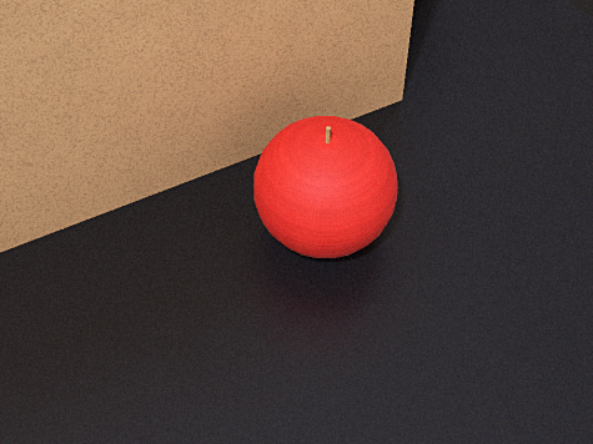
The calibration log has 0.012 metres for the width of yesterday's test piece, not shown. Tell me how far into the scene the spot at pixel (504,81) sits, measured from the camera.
0.723 metres.
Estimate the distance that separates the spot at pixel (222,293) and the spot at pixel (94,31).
0.157 metres.
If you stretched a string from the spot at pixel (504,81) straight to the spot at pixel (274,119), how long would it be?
0.158 metres.
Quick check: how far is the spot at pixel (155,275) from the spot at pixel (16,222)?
0.08 metres.
